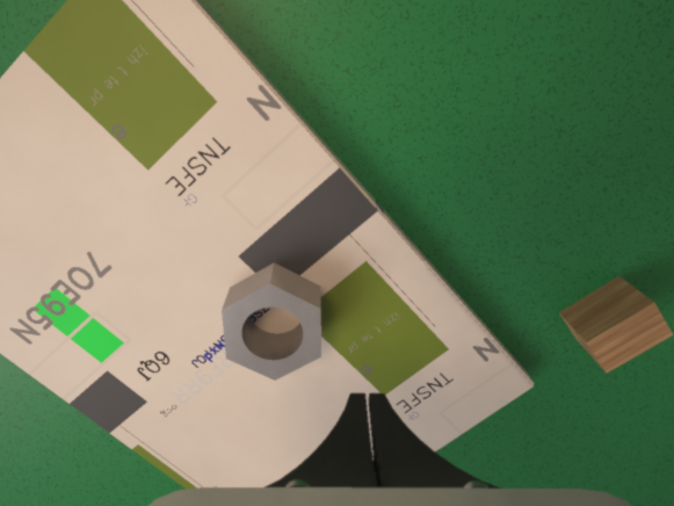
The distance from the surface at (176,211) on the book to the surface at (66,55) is 6.6 centimeters.
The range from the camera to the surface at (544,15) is 18.6 centimeters.
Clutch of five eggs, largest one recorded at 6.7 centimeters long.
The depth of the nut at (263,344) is 21 centimeters.
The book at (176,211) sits 19.8 centimeters from the camera.
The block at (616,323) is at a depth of 20.9 centimeters.
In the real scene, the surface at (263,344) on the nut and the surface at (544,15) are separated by 16.9 centimeters, point to point.
